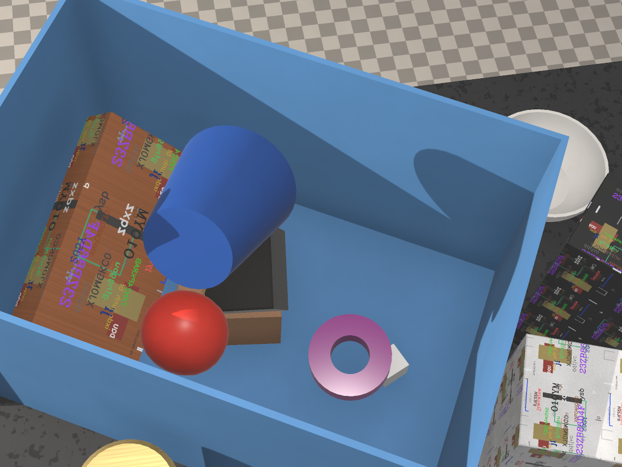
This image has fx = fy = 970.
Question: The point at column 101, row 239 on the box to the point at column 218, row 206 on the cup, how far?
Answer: Straight line: 16.6 cm.

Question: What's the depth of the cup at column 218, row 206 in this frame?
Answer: Roughly 61.5 cm from the viewpoint.

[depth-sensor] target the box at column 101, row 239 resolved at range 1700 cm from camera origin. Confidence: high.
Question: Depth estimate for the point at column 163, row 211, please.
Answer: It's about 61.3 cm away.

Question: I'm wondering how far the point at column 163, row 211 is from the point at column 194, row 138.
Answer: Around 8.5 cm, point to point.

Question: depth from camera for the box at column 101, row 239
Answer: About 74.3 cm, going by the photo. Is 1700 cm a typo?

